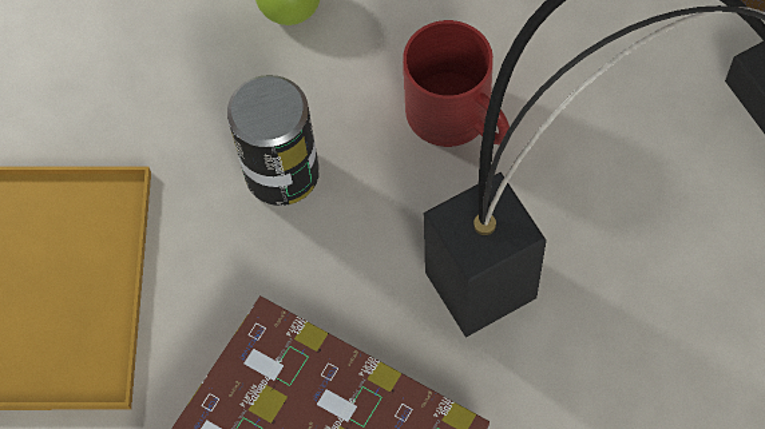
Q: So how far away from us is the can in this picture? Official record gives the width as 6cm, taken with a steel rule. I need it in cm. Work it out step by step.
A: Real size = 6.0 cm, as given
Edge pixels: (236, 149), (312, 131)
Size in the image = √((312 - 236)² + (149 - 131)²) = 78 px
Focal length ≈ 1450 px
Distance from the camera = focal length · real size / size in the image = 1450 · 6.0 / 78 = 111.5 cm
